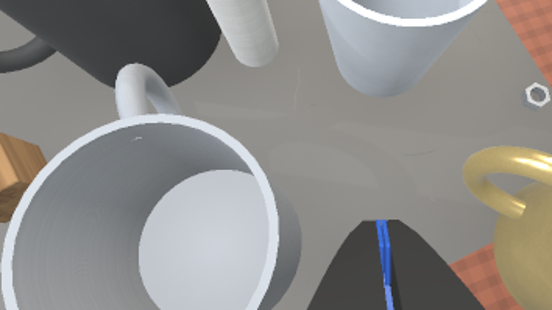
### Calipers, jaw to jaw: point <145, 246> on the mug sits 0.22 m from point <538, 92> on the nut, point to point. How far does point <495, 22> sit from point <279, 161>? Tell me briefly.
Straight line: 0.151 m.

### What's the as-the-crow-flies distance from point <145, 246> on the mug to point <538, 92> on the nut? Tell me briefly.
0.22 m

